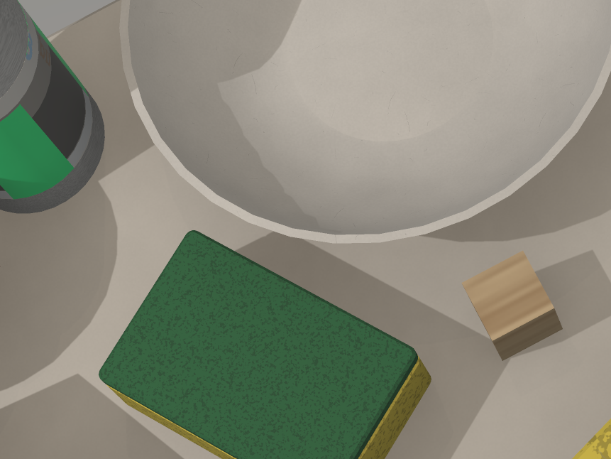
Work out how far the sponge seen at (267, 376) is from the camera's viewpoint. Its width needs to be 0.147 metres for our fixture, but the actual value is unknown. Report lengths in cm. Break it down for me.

Real size ≈ 6.1 cm
Edges: (219, 456), (312, 293)
Size in the image = √((312 - 219)² + (456 - 293)²) = 188 px
Focal length ≈ 2520 px
Depth = focal length · real size / size in the image = 2520 · 6.1 / 188 = 81.8 cm
